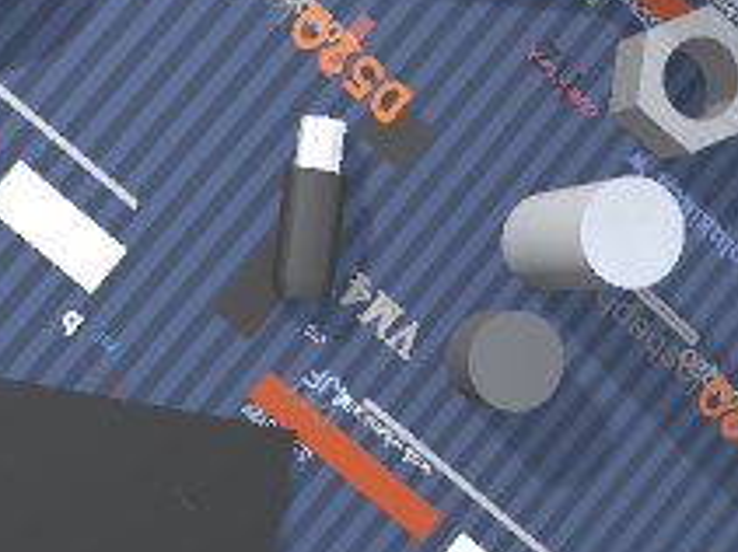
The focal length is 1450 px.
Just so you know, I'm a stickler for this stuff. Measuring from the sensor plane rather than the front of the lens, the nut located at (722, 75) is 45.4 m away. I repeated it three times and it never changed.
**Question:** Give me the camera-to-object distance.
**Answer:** 45.4 m can't be right. It looks like about 45.4 cm.

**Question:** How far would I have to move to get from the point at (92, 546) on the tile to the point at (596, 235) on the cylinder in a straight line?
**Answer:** 16.7 cm.

